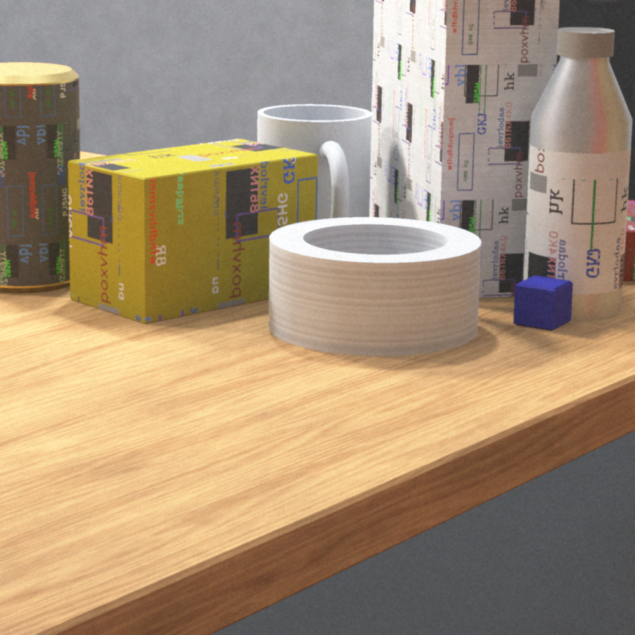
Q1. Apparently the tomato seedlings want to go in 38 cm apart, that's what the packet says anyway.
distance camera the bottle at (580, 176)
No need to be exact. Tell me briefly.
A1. The camera is 100 cm from the bottle at (580, 176).

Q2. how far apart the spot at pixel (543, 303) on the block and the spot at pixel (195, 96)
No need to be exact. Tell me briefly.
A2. It's about 393 cm.

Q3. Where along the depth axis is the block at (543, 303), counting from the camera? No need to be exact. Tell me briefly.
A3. Roughly 100 cm from the viewpoint.

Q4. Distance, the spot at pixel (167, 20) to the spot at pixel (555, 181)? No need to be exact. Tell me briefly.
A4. Roughly 392 cm in a straight line.

